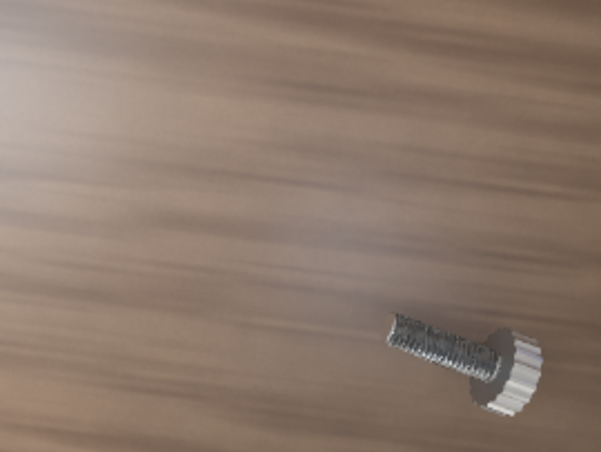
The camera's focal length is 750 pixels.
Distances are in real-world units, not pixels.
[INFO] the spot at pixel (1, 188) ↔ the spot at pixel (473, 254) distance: 111 millimeters
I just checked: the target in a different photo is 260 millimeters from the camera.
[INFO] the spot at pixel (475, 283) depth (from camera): 182 millimeters
